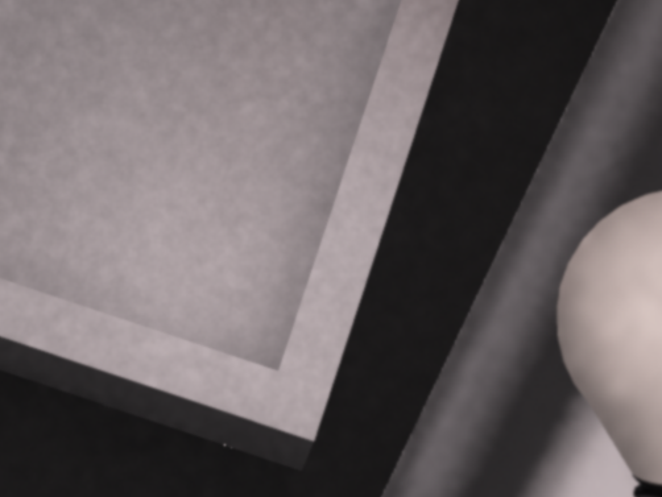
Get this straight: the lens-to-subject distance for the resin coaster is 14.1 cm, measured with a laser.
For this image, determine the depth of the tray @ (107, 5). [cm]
Maybe 42.3 cm.
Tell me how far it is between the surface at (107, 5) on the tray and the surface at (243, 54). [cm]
I'd say 2.1 cm.
